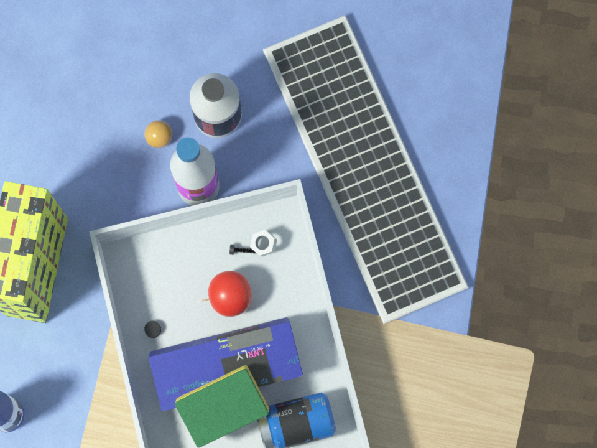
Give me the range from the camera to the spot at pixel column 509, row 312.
3.36 m

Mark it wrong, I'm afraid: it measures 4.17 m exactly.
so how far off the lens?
4.17 m

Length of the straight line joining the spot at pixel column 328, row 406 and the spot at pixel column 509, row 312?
1.32 m

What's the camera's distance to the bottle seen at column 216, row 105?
2.96 m

